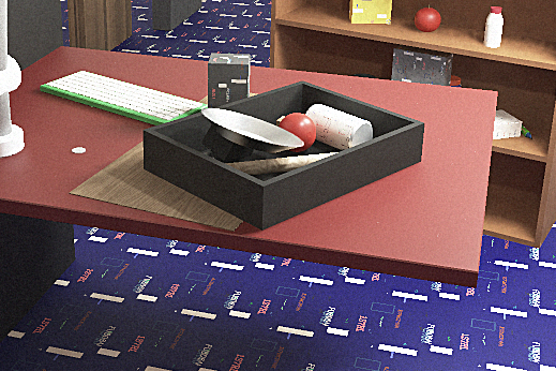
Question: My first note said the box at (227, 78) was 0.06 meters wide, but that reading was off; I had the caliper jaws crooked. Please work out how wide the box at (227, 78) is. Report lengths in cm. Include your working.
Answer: Depth ≈ 182.0 cm
Endpoints: (208, 80), (249, 80)
Apparent size = 249 - 208 = 41 px
Focal length ≈ 940 px
Physical size = depth × apparent size / focal length = 182.0 × 41 / 940 = 7.9 cm
